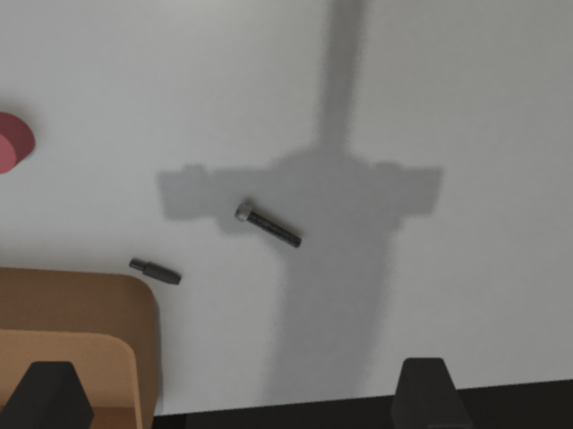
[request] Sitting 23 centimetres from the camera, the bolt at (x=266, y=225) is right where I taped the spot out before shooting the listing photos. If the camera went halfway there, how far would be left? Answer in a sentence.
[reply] It works out to 11.5 centimetres.
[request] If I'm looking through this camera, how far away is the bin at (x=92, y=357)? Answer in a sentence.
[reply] It's 29 centimetres away.
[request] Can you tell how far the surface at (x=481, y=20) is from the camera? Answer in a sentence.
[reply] It's 18.4 centimetres away.
